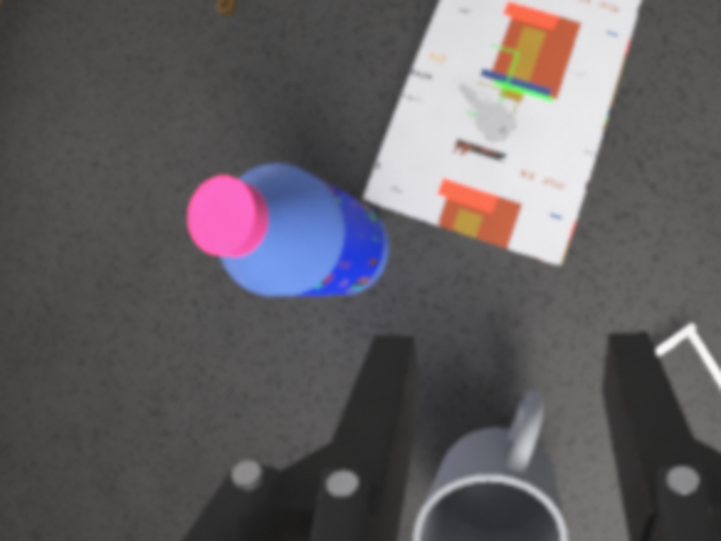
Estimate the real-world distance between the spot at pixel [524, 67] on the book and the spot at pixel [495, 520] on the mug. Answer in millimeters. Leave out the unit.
292
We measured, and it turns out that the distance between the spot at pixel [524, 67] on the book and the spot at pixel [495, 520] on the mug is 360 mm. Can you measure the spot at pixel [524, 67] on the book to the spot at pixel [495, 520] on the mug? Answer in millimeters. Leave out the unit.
360
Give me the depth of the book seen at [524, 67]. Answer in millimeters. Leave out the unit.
414
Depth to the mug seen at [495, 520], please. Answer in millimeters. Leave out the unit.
423
